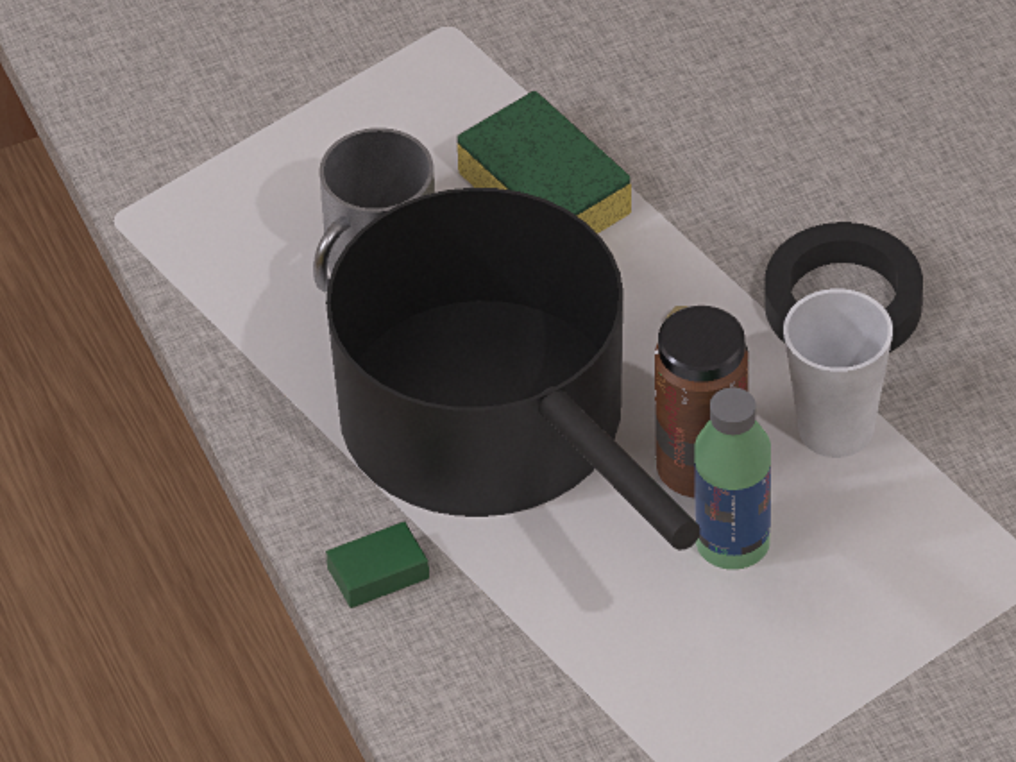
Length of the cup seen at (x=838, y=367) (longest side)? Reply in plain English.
Along its longest axis, the cup seen at (x=838, y=367) measures 0.12 metres.

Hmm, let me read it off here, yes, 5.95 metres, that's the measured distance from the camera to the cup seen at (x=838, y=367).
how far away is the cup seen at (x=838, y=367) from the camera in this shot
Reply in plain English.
The z-distance from the camera to the cup seen at (x=838, y=367) is 5.95 metres.

